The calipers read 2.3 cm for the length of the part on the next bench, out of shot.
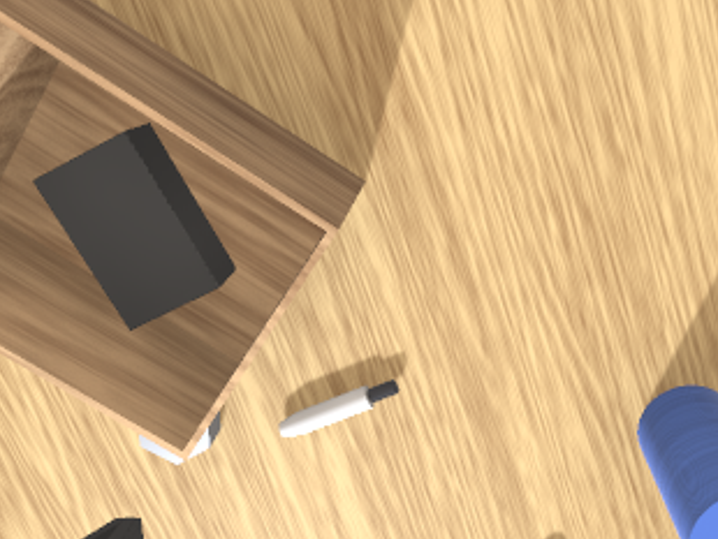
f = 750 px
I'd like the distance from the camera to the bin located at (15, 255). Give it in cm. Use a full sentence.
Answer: Along the camera's viewing axis, the bin located at (15, 255) is 26 cm out.
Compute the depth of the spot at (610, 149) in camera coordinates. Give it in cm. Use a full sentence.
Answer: The camera depth at the spot at (610, 149) is 24.2 cm.
